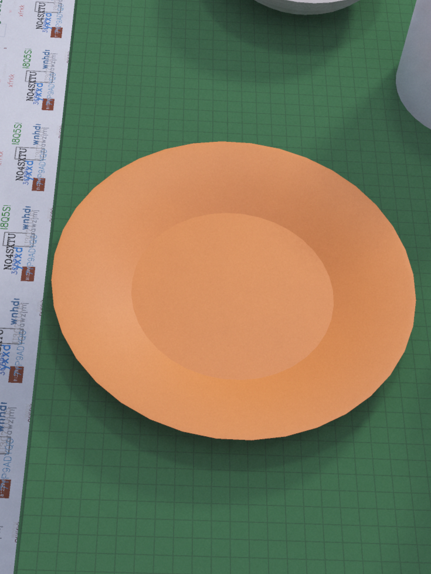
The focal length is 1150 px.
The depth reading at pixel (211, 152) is 638 millimetres.
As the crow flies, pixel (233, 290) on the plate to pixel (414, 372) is 102 millimetres.
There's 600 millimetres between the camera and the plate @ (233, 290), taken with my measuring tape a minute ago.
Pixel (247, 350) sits 579 millimetres from the camera.
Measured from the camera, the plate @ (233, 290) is 600 millimetres away.
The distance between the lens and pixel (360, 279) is 602 millimetres.
